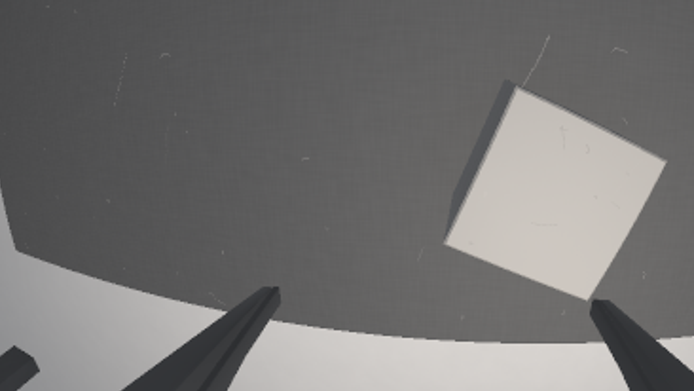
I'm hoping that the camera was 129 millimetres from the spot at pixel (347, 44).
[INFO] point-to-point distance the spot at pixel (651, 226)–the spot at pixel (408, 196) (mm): 106
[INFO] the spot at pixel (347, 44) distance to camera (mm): 161
